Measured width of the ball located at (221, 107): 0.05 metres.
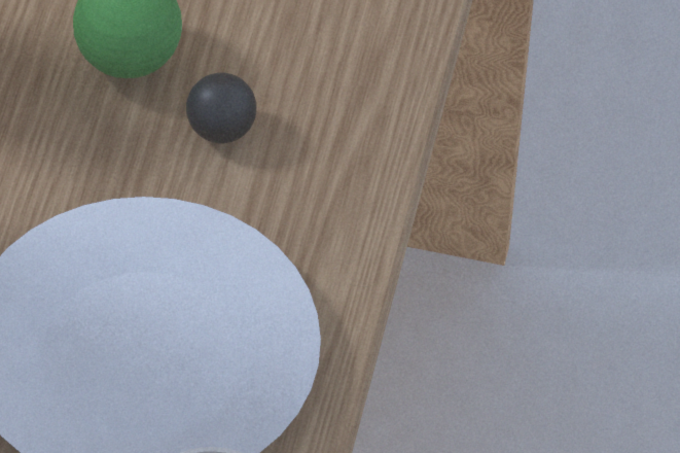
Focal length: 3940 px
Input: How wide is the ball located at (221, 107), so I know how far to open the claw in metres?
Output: 0.05 metres
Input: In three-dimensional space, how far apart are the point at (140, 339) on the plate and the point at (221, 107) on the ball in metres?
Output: 0.19 metres
